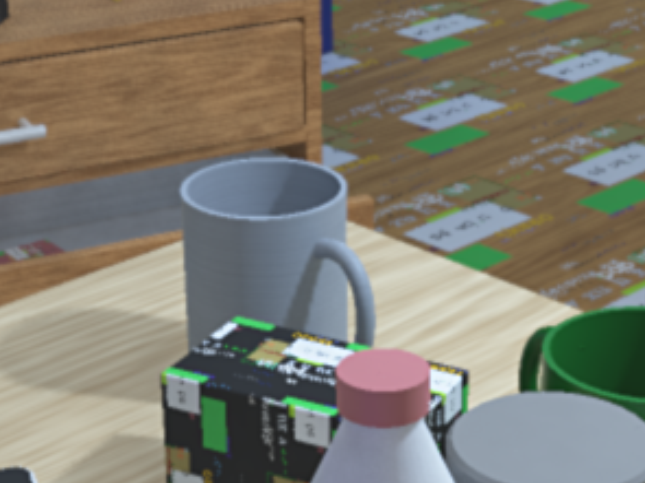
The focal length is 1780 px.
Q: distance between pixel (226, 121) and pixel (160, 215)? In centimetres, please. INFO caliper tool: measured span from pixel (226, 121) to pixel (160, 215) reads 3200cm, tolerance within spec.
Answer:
About 19.9cm, going by the photo. Is 3200cm a typo?
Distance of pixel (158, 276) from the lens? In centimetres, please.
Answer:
around 107.1cm
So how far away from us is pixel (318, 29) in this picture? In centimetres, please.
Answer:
around 165.6cm
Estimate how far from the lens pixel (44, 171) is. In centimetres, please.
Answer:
around 157.1cm
